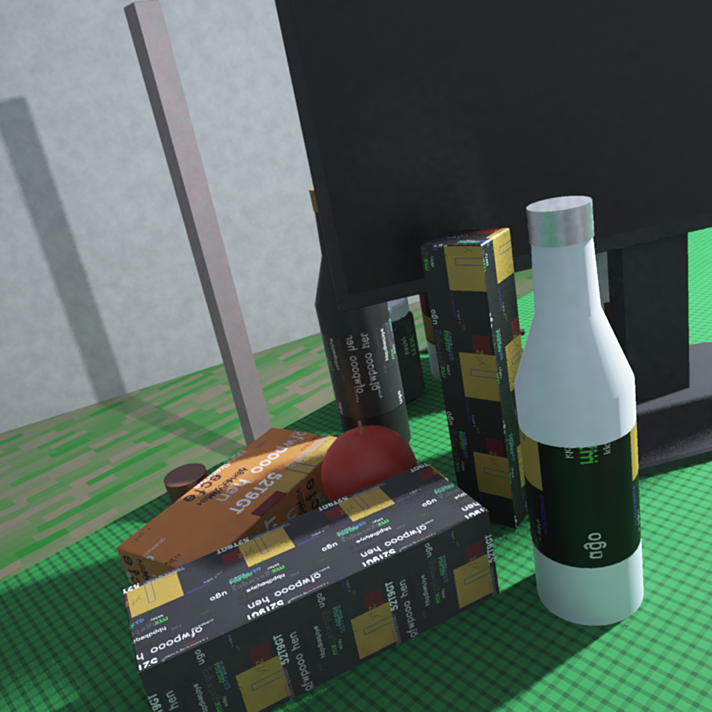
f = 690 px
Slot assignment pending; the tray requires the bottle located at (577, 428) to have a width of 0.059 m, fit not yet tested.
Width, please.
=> 0.058 m
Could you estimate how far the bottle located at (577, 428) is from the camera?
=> 0.339 m
